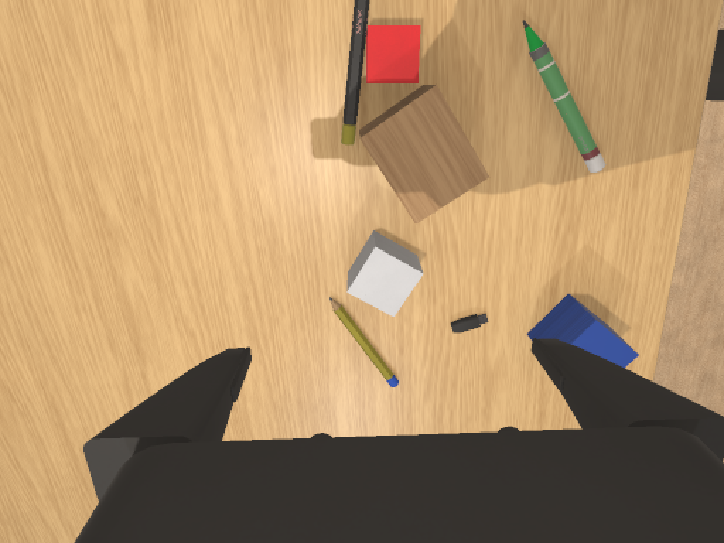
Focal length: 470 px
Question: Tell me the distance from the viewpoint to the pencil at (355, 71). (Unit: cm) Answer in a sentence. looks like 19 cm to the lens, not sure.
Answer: The depth is 30.1 centimeters.

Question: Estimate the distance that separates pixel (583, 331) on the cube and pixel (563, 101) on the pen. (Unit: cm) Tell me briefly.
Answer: approx 15.9 centimeters

